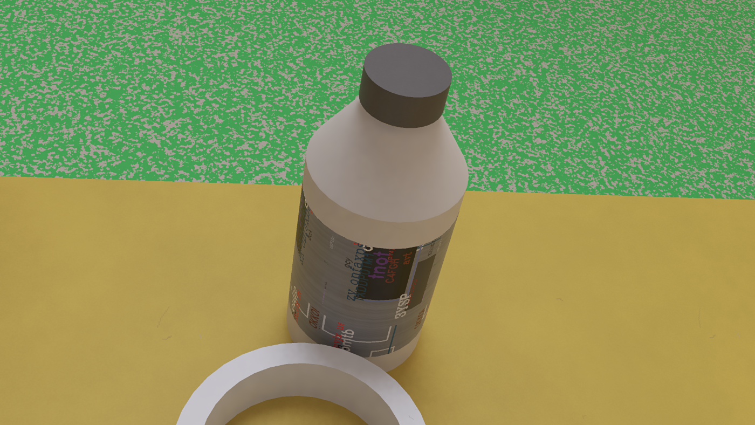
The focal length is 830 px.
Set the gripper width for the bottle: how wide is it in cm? about 5.9 cm
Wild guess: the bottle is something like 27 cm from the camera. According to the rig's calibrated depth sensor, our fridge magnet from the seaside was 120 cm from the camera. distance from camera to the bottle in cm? about 28.7 cm
